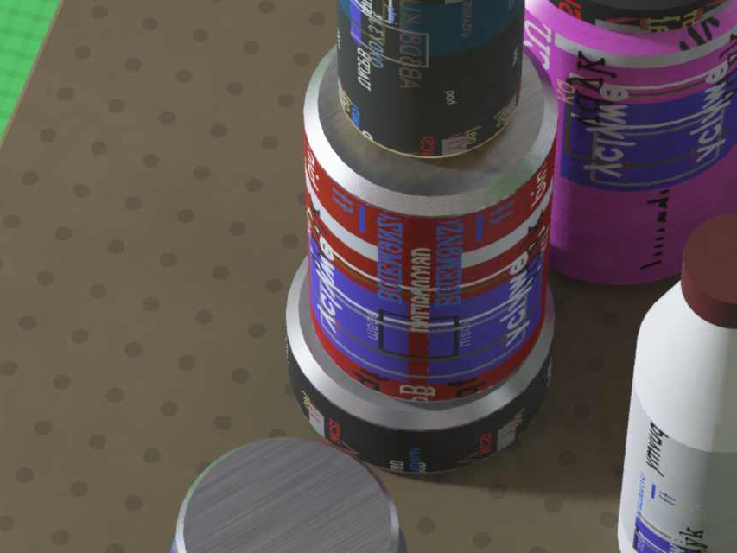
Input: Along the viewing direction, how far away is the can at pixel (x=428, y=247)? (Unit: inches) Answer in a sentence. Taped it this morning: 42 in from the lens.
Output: The range from the camera to the can at pixel (x=428, y=247) is 42 in.
